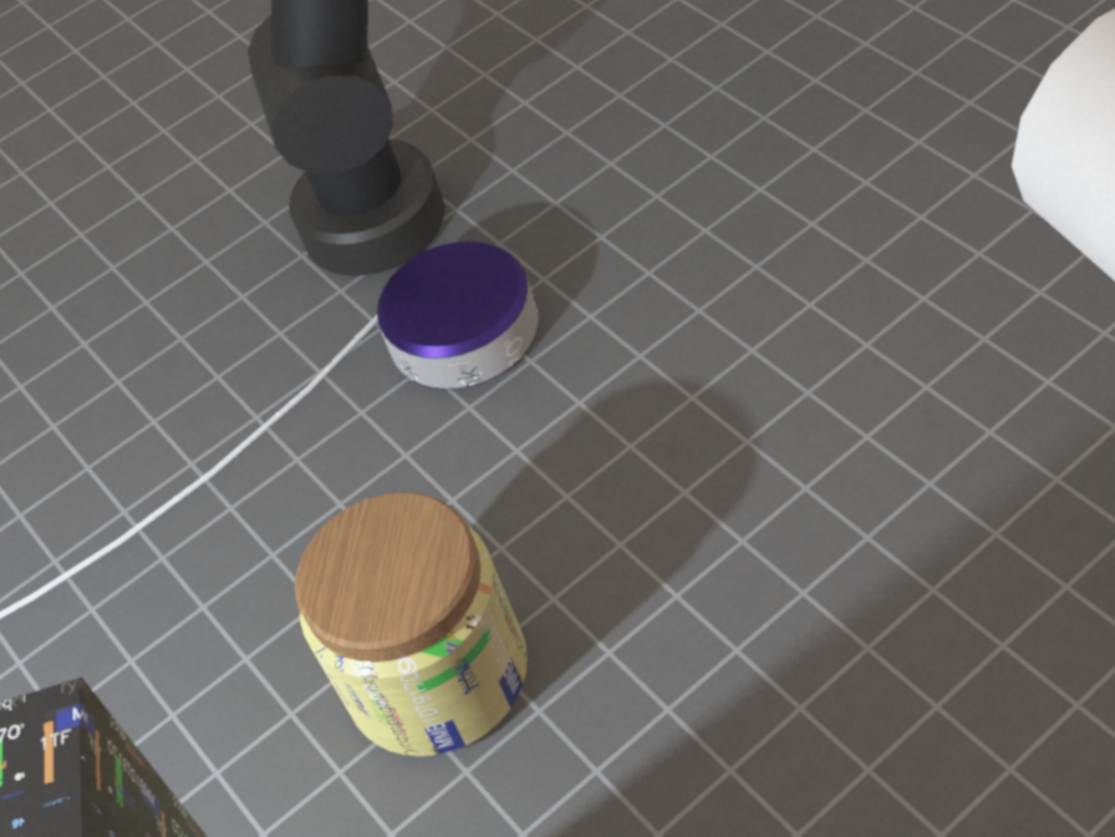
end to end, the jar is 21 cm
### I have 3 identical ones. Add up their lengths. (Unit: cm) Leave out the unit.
63

